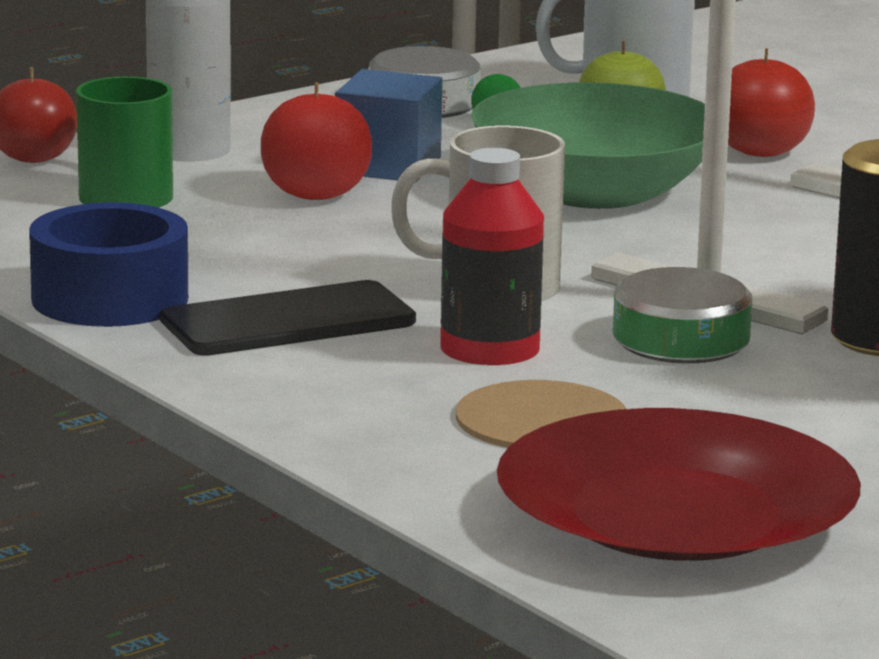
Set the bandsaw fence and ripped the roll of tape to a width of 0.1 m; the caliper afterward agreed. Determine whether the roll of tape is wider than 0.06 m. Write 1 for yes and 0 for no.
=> 1
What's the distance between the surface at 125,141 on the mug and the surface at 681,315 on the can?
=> A string stretched from the surface at 125,141 on the mug to the surface at 681,315 on the can would measure 0.46 m.
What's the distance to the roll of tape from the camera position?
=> The distance from the camera to the roll of tape is 2 m.
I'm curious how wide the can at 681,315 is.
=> The span of the can at 681,315 from edge to edge is 0.09 m.
